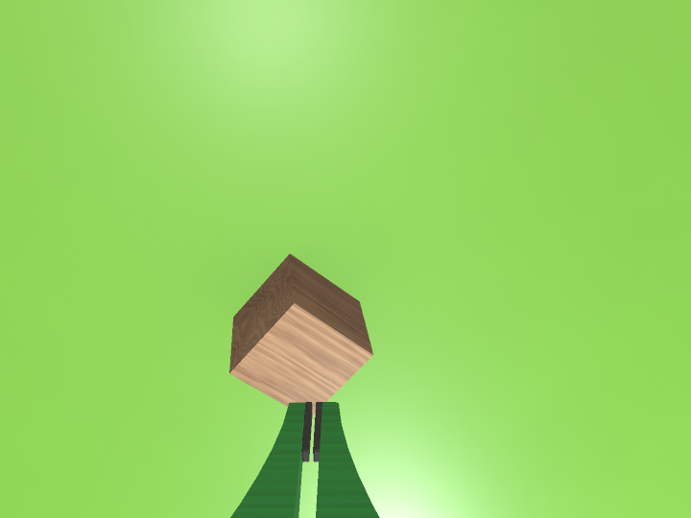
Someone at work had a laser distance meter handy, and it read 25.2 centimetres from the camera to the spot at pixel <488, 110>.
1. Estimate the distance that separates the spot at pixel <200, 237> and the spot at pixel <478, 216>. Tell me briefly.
It comes to 11.9 centimetres.
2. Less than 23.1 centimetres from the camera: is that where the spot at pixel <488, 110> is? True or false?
False.
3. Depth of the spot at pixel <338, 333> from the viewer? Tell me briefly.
That's 24.5 centimetres.
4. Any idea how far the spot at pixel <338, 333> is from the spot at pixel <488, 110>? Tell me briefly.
Straight line: 10.6 centimetres.
